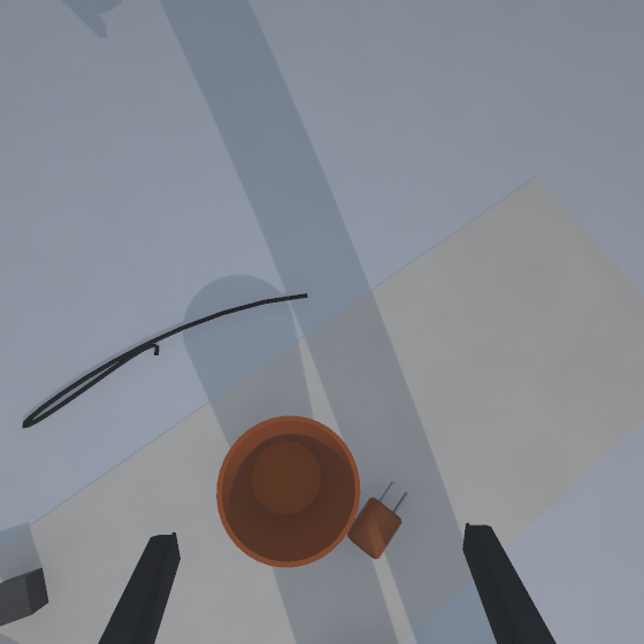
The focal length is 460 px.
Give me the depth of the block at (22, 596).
11.6 inches
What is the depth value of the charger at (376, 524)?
12.6 inches
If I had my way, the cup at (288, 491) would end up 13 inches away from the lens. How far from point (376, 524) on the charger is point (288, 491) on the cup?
2.7 inches
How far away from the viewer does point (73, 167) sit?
15.5 inches
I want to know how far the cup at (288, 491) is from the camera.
13.5 inches
